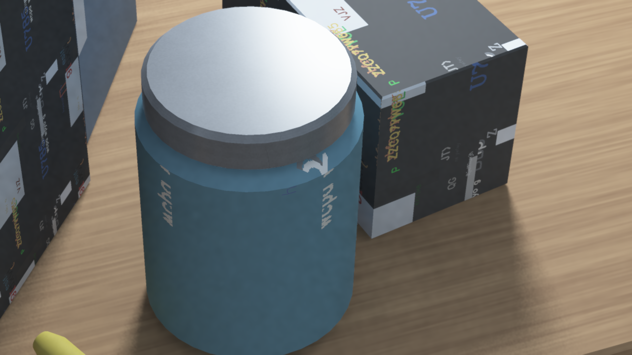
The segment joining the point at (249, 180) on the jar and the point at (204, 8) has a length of 23 centimetres.
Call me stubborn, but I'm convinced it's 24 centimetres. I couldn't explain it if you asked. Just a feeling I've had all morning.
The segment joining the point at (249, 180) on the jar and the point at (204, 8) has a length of 23 centimetres.
